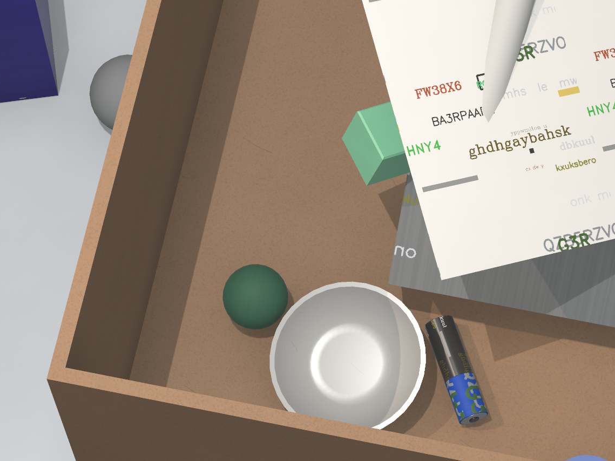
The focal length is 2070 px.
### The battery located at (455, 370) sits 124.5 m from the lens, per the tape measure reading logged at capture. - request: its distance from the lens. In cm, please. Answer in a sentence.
It looks closer to 124.5 cm, so I'd double-check that 124.5 m.

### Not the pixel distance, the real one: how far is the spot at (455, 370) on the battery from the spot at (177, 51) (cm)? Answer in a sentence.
That's roughly 25.4 cm.

